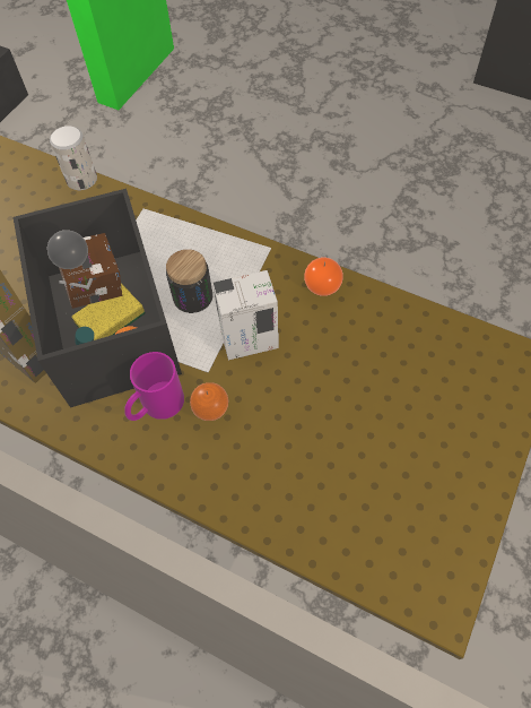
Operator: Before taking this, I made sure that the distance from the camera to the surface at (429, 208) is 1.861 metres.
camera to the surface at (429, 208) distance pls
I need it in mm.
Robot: 1861 mm
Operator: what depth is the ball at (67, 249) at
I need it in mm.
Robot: Roughly 948 mm
